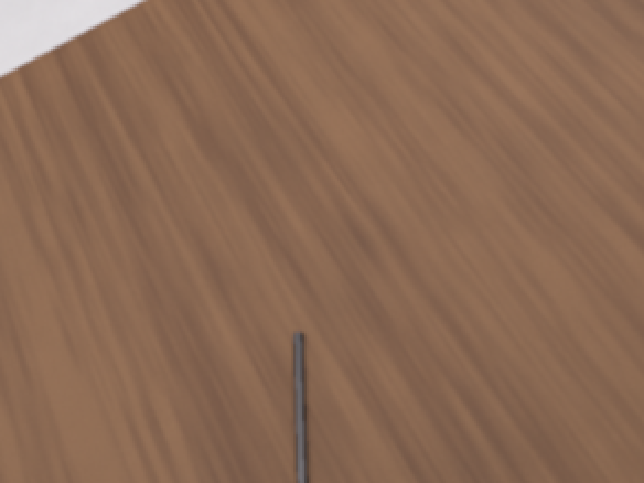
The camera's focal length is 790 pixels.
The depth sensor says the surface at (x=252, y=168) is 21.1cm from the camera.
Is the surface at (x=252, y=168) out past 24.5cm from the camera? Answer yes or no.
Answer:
No.
